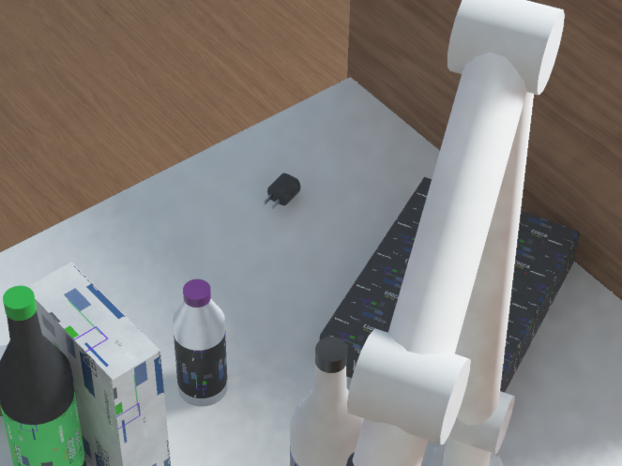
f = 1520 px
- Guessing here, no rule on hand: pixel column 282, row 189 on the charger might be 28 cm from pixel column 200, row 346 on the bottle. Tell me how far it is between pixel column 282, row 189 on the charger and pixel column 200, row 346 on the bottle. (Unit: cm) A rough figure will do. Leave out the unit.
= 35
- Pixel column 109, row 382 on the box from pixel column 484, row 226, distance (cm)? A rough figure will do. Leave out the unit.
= 54
